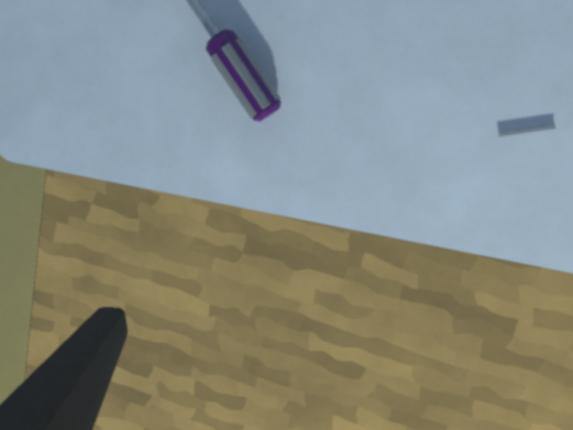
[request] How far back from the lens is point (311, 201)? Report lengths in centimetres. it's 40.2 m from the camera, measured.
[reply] I think there's been a mix-up: it looks like 40.2 cm, not 40.2 m.
